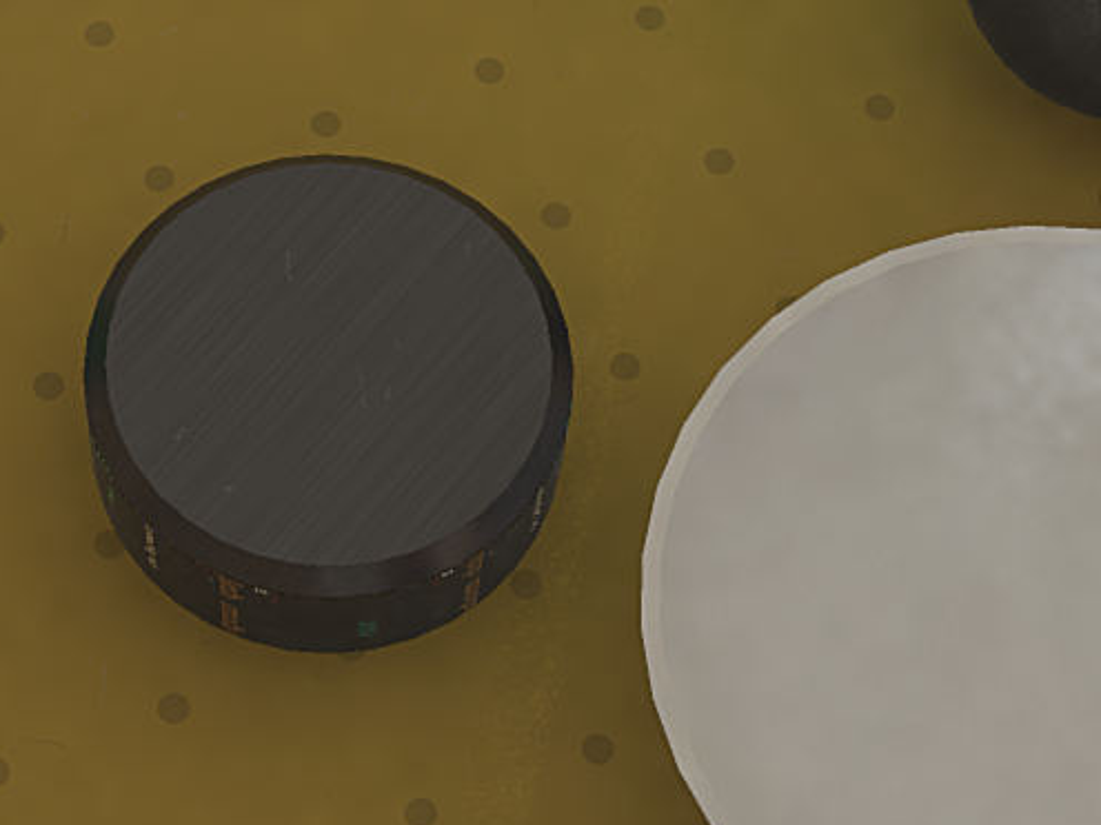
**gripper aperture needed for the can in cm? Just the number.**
8.3

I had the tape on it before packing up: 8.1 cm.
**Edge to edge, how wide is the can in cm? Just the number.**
8.1

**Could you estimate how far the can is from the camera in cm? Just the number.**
56.6

